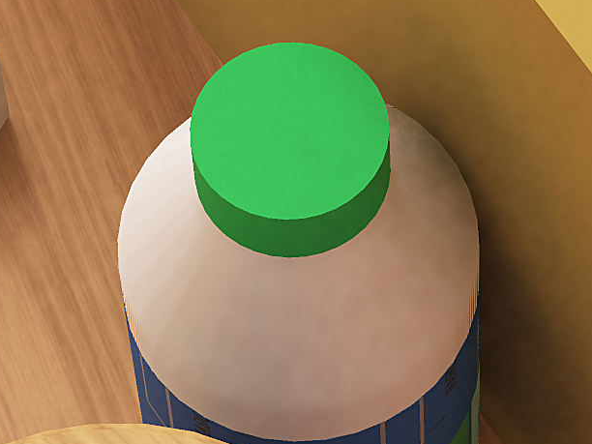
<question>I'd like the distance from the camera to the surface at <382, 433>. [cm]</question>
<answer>It's 73.6 centimeters away.</answer>
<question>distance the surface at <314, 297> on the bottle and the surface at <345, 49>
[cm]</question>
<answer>roughly 6.8 centimeters</answer>
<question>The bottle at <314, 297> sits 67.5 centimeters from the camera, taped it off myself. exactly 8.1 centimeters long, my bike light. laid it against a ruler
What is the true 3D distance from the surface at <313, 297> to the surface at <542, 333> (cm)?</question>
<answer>I get 5.2 centimeters.</answer>
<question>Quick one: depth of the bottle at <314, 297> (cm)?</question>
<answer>The depth is 67.5 centimeters.</answer>
